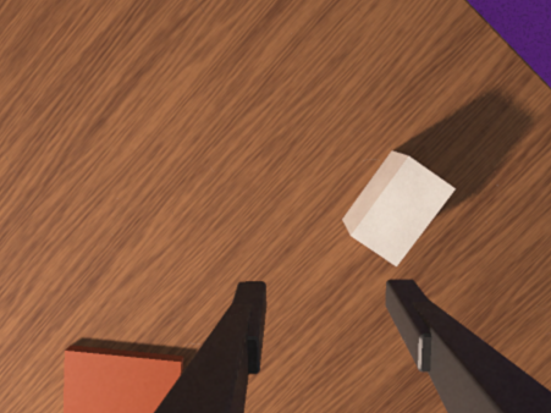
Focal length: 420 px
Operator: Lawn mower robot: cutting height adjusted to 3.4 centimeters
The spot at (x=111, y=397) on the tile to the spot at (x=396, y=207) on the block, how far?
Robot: 22.1 centimeters.
